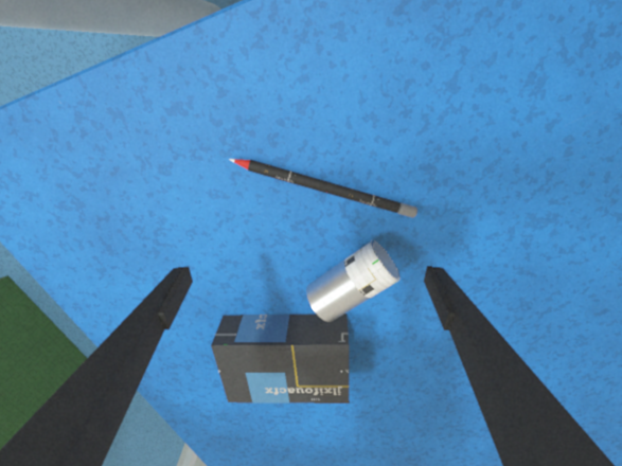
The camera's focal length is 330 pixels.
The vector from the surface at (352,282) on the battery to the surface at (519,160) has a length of 13.2 centimetres.
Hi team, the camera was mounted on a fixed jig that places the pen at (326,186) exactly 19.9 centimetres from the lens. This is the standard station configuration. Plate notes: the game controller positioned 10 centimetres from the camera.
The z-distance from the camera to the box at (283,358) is 24 centimetres.
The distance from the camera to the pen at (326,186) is 19.9 centimetres.
